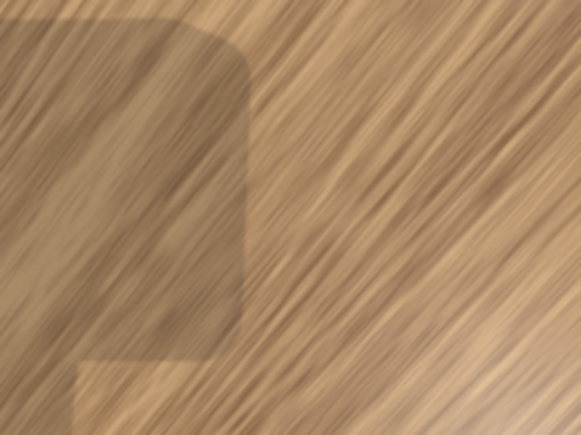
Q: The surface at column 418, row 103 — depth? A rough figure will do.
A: around 15 cm
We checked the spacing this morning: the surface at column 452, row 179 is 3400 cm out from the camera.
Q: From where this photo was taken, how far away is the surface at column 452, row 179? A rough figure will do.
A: I think there's been a mix-up: it looks like 15 cm, not 3400 cm.
